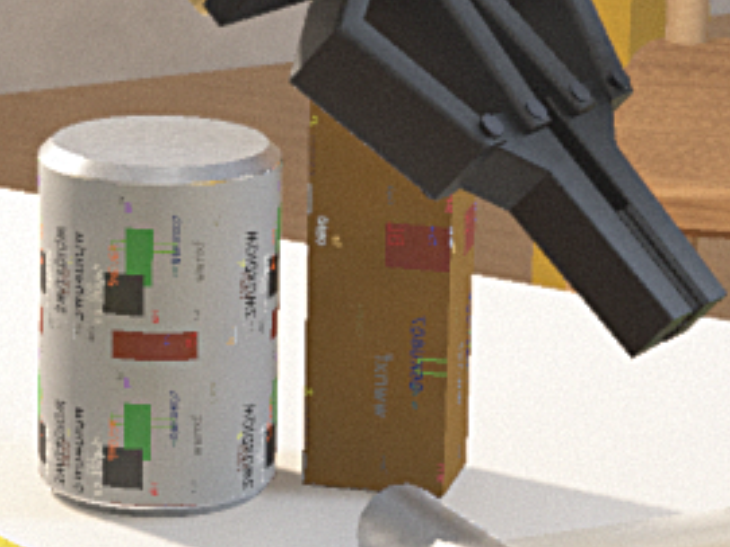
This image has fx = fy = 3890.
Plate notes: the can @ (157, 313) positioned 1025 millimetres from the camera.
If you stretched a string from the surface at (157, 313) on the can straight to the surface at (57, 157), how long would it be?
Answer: 50 millimetres.
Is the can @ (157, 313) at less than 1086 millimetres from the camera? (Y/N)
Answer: Y.
